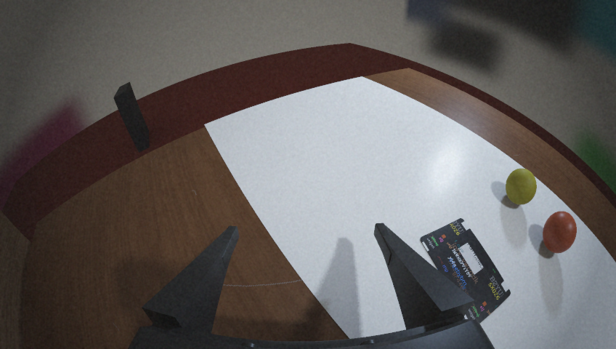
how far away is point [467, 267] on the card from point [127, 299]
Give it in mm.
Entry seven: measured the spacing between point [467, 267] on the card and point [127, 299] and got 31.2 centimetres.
312 millimeters
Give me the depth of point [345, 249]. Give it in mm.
roughly 178 millimeters
